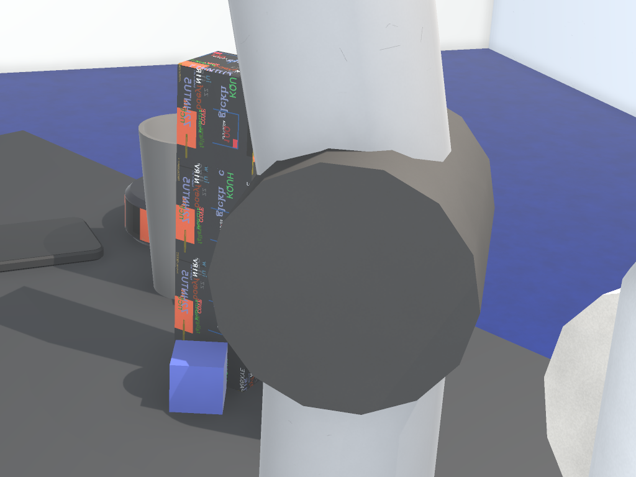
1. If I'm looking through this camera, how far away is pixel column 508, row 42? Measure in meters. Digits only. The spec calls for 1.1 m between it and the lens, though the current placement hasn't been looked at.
4.466
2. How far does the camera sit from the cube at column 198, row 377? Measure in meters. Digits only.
0.66
